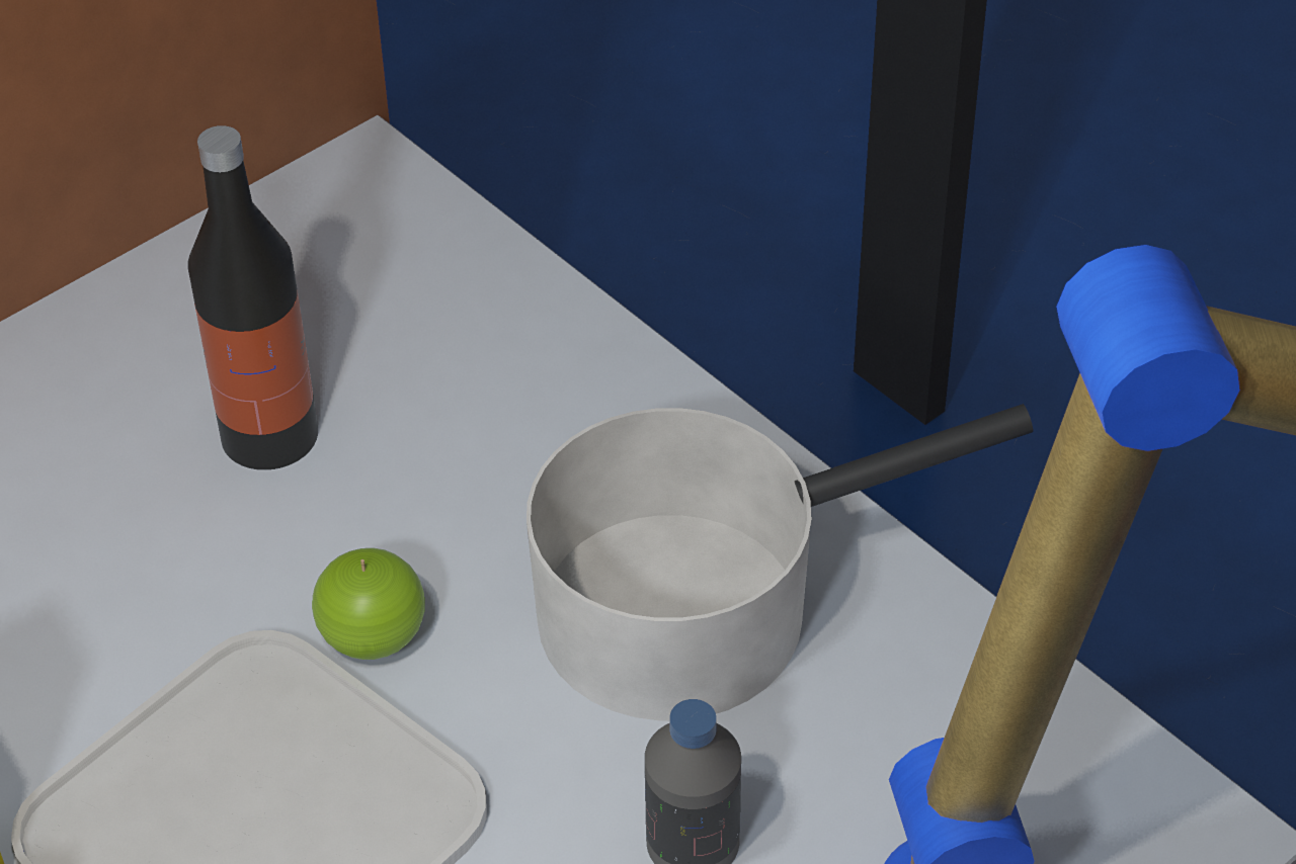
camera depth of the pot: 1.95 meters.
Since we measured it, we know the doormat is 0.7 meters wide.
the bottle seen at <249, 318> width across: 0.07 meters.
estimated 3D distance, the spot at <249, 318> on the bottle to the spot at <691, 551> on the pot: 0.37 meters.
